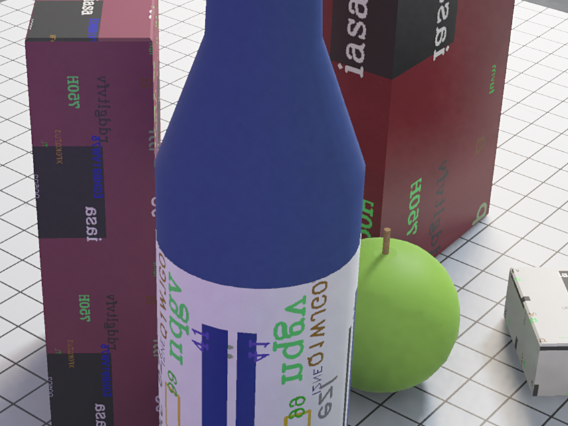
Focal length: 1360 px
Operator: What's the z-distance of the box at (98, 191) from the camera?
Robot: 42.6 centimetres from the camera.
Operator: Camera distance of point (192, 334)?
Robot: Somewhere near 38.9 centimetres.
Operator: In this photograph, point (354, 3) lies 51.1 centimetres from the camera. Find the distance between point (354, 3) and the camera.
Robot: The stated value is 51.1 centimetres.
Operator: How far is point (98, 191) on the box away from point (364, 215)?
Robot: I get 15.5 centimetres.
